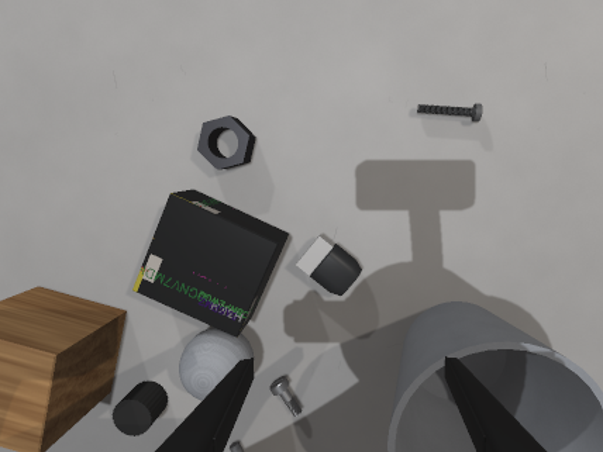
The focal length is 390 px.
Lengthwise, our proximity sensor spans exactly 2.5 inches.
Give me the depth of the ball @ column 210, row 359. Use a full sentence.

Along the camera's viewing axis, the ball @ column 210, row 359 is 8.3 inches out.

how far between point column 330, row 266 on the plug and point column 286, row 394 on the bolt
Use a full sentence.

Going straight from point column 330, row 266 on the plug to point column 286, row 394 on the bolt covers 3.4 inches.

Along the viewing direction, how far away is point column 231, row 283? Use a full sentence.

The camera sees point column 231, row 283 at a depth of 8.3 inches.

